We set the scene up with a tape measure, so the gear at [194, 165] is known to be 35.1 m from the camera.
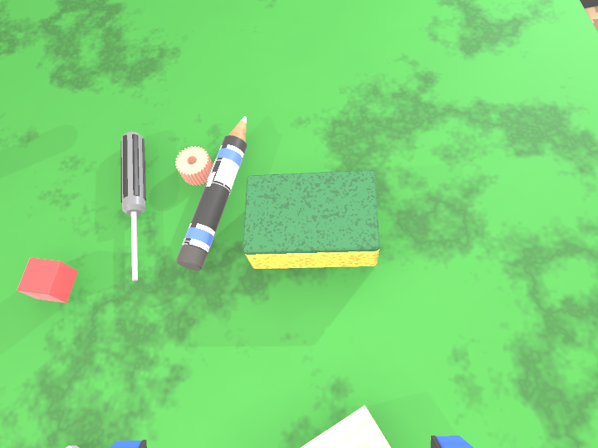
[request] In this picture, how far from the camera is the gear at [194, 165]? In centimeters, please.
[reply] About 35.1 centimeters, going by the photo. Is 35.1 m a typo?
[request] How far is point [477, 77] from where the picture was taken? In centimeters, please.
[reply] 37.7 centimeters from the camera.
